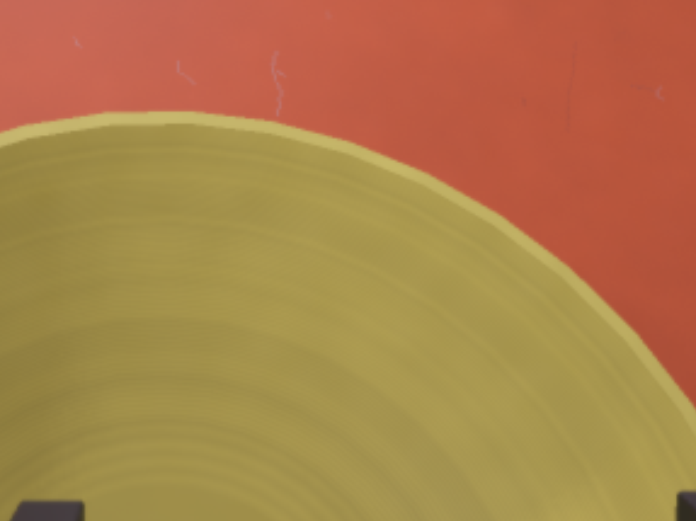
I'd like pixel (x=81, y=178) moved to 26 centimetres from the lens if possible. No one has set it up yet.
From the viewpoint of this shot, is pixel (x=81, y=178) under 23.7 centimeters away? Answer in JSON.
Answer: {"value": true}
